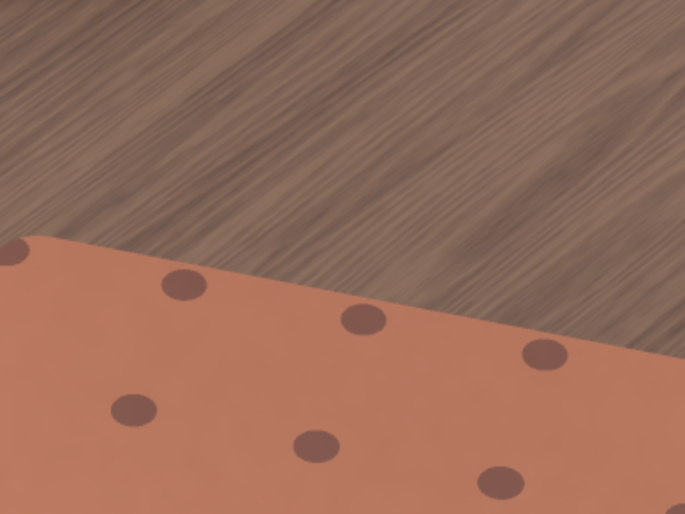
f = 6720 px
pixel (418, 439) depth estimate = 6.9 ft.
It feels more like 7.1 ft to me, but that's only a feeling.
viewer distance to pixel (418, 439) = 6.9 ft.
